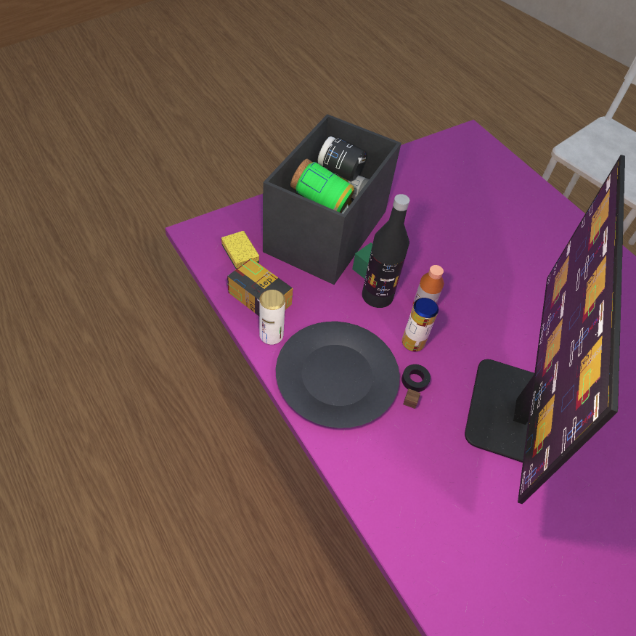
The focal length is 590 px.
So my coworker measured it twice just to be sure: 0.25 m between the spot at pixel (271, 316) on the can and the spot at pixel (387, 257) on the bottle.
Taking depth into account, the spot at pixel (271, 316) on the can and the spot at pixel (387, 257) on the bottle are 0.25 m apart.
